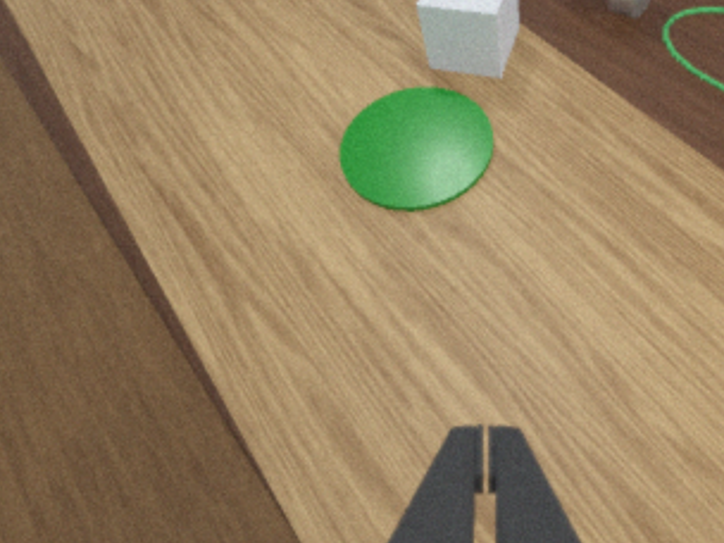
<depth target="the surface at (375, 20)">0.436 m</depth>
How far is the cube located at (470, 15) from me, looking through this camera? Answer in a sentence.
The range from the camera to the cube located at (470, 15) is 0.341 m.
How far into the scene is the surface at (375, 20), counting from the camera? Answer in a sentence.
The camera is separated from the surface at (375, 20) by 0.436 m.
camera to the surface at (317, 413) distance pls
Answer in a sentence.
Along the camera's viewing axis, the surface at (317, 413) is 0.301 m out.
